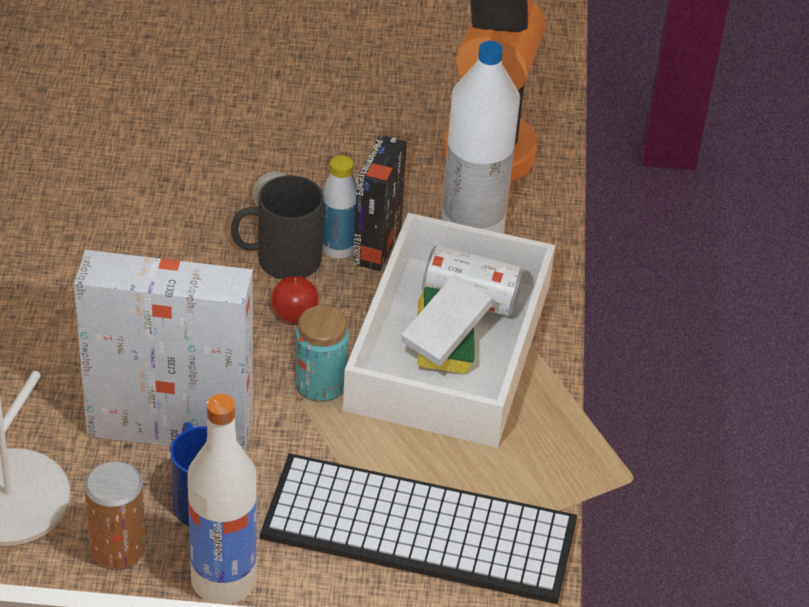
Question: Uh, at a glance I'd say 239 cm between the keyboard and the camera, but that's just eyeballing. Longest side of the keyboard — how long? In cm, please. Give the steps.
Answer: Distance ≈ 246.7 cm
Endpoints: (274, 494), (567, 559)
Span in pixels = √((567 − 274)² + (559 − 494)²) = 300 px
Focal length ≈ 2080 px
Real span = distance × span in pixels ÷ focal length = 246.7 × 300 ÷ 2080 = 35.6 cm
